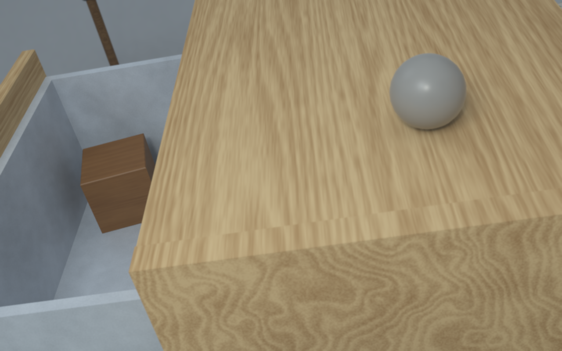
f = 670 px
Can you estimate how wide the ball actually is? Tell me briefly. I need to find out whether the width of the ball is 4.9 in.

My estimate is 1.5 in.

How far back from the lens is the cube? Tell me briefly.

It's roughly 22.6 in from the lens.

